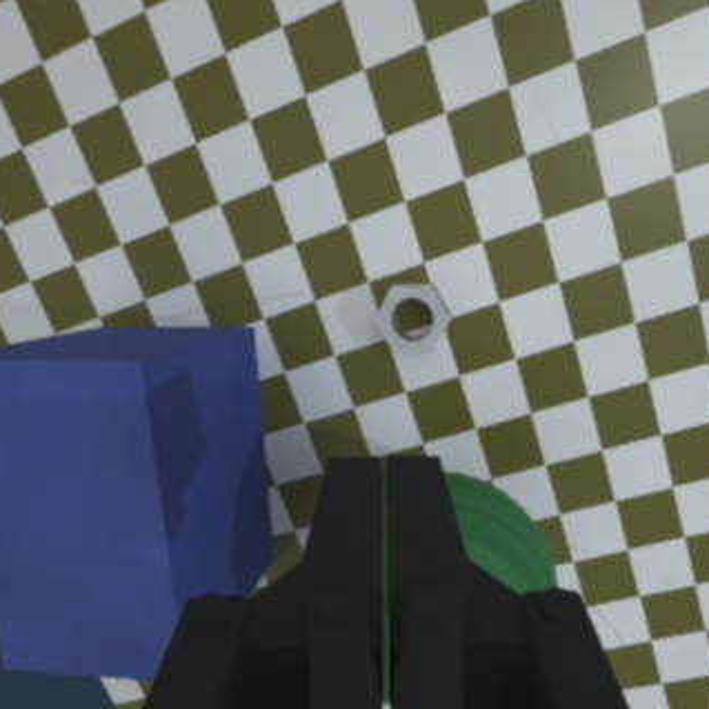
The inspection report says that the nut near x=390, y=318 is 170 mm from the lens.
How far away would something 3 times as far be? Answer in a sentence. That would be 510 mm.
